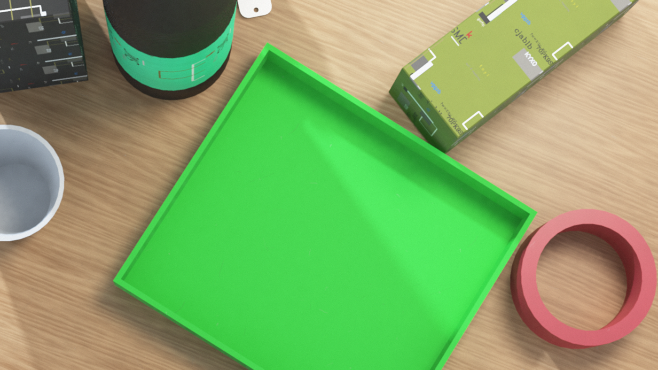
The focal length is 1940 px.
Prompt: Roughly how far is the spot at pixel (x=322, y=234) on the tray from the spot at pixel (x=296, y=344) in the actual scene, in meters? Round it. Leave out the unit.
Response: 0.08

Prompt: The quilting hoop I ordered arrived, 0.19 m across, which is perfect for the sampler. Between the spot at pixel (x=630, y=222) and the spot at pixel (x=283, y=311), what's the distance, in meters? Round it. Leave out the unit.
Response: 0.26

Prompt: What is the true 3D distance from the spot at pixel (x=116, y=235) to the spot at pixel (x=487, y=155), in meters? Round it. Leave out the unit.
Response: 0.28

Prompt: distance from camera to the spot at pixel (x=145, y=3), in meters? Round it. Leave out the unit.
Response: 1.17

